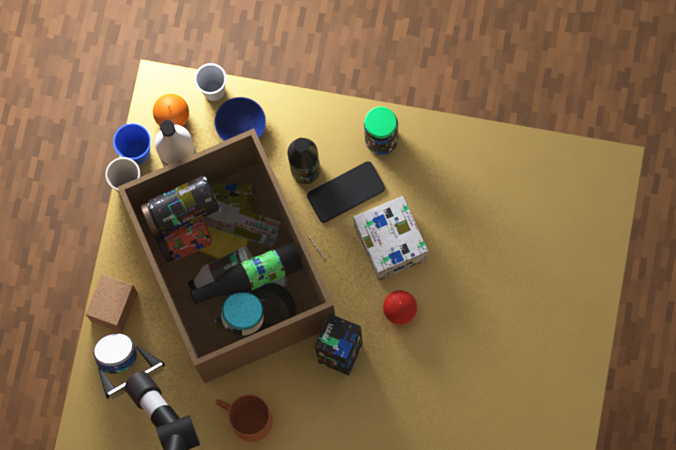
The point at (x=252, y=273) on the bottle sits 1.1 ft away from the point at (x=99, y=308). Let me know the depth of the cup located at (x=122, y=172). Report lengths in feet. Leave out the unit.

14.3

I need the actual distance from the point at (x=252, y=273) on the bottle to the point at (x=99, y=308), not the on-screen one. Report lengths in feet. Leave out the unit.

1.1

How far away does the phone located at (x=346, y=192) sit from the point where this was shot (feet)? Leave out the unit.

14.3

